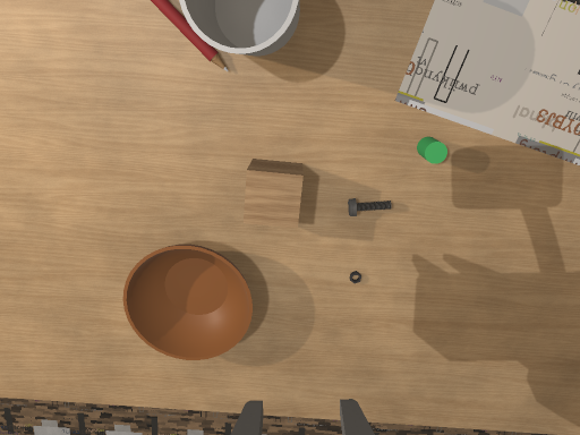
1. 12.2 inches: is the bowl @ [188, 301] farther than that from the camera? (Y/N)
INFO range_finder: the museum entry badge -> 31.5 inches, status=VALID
Y
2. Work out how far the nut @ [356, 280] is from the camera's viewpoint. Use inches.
16.4 inches
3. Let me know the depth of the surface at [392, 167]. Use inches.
15.1 inches
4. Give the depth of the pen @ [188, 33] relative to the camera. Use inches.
13.5 inches
